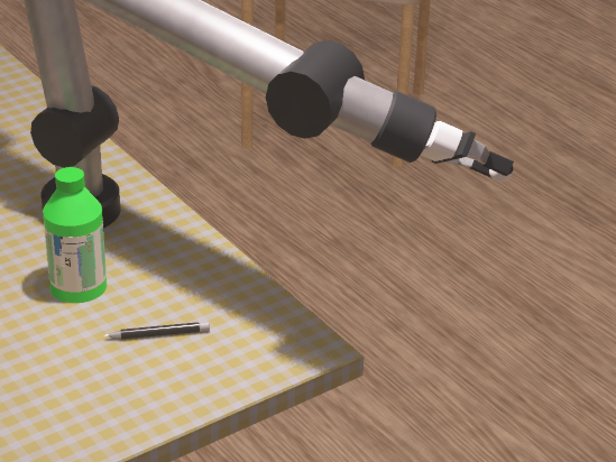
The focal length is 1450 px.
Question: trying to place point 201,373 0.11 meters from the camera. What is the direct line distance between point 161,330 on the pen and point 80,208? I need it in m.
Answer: 0.15 meters

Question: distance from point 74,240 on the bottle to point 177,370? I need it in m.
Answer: 0.18 meters

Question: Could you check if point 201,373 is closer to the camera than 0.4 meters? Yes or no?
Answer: no

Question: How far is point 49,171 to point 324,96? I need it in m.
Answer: 0.57 meters

